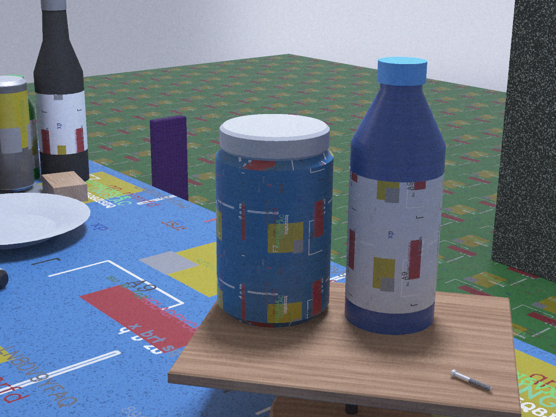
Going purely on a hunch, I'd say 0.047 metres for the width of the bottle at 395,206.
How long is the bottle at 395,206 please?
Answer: 0.175 metres
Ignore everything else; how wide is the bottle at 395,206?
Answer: 0.058 metres
